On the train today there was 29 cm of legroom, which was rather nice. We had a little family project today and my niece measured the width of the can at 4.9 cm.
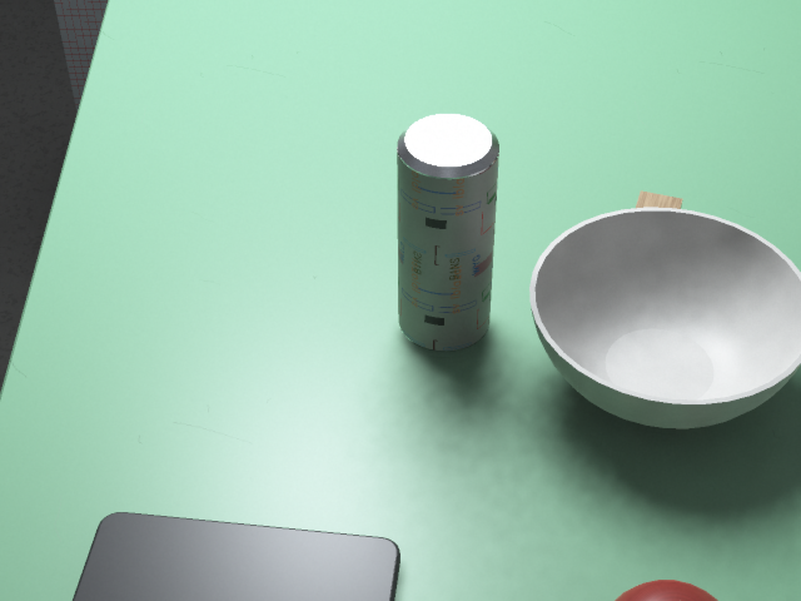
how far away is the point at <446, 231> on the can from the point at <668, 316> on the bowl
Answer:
15.5 cm
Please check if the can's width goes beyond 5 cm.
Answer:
Nope
